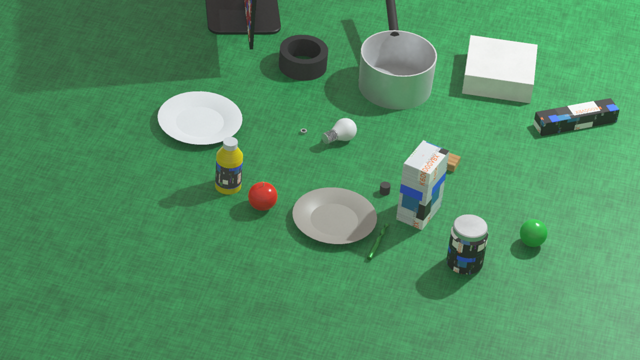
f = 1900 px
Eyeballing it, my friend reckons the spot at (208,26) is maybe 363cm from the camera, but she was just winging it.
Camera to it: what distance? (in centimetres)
440cm, roughly.
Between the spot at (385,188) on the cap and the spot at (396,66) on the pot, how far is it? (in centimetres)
approx 45cm
